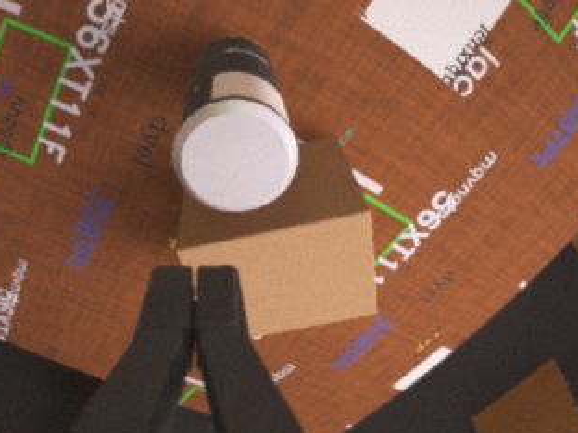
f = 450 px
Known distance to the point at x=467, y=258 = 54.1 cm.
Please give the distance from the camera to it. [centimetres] 54.1 cm.
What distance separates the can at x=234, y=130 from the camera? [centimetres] 23.1 cm.
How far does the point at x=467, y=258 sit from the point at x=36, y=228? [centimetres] 51.8 cm.
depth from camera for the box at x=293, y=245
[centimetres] 33.6 cm.
